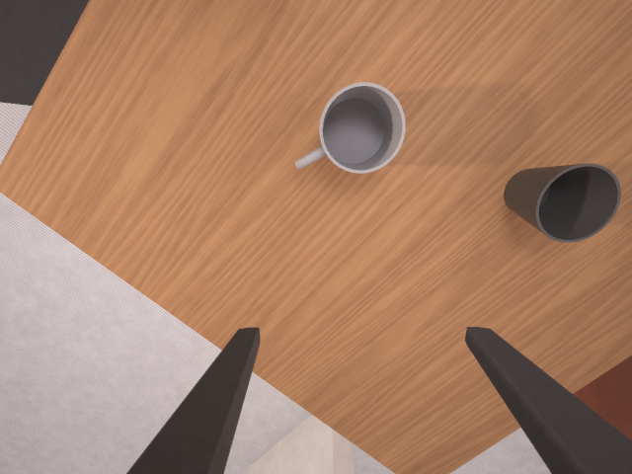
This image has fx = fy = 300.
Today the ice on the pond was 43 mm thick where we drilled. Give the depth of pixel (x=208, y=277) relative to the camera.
Approx. 442 mm
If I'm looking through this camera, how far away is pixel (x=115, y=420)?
Approx. 1547 mm
